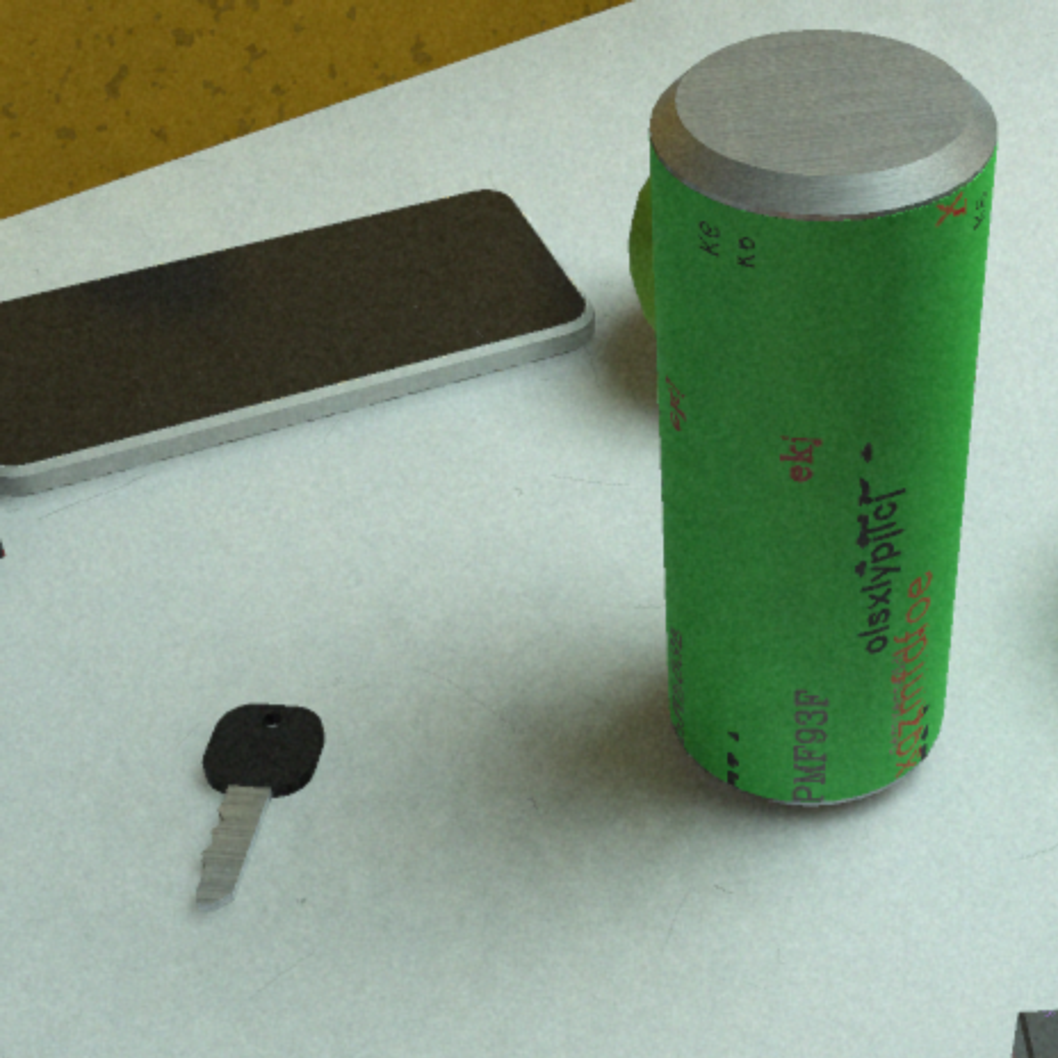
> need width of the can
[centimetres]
5.1 centimeters
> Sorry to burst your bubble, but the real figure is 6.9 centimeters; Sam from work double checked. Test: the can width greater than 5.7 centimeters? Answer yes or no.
Yes
